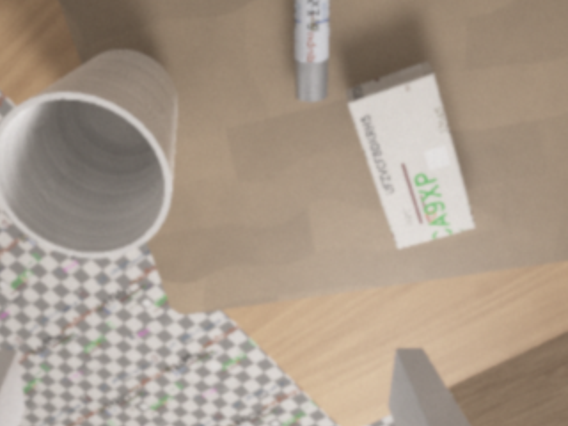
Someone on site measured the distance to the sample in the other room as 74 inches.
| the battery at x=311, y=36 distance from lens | 14.7 inches |
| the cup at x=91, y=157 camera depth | 15.8 inches |
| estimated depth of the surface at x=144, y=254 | 56.6 inches |
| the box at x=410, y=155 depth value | 15.9 inches |
